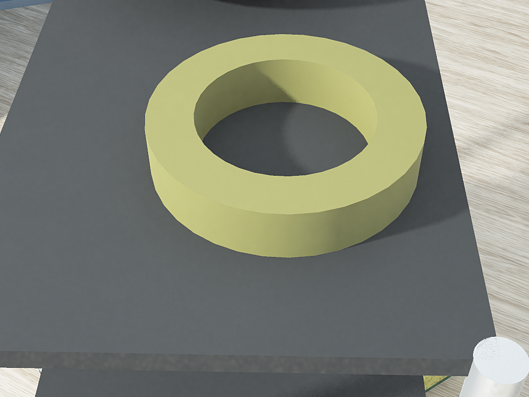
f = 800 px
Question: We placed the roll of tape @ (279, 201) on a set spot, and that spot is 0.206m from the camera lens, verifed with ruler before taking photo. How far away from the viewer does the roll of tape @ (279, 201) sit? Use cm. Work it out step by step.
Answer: Depth = 20.6 cm (your figure)
Answer: 20.6 cm
